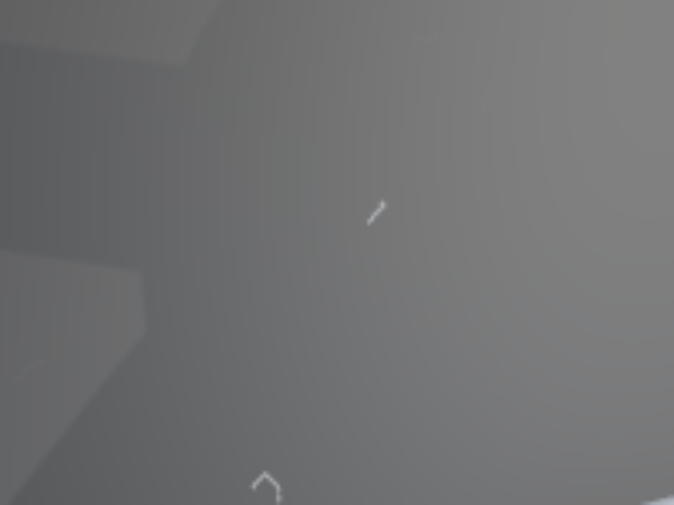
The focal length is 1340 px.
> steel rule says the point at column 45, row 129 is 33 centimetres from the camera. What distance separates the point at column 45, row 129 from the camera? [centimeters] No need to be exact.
33 centimetres
